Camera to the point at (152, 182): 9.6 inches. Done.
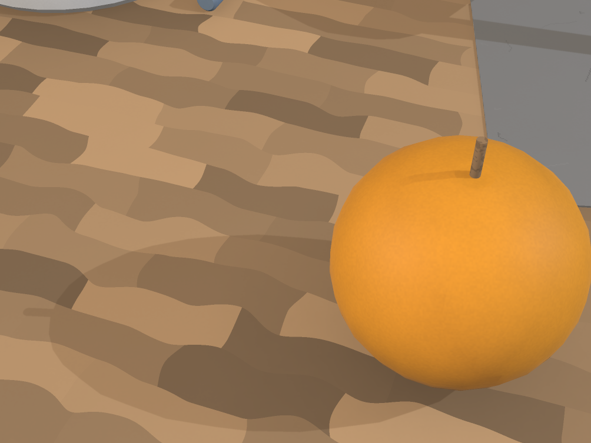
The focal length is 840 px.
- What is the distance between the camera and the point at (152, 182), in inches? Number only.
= 9.6
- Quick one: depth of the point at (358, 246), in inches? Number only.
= 6.8
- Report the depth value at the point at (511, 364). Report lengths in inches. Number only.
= 6.7
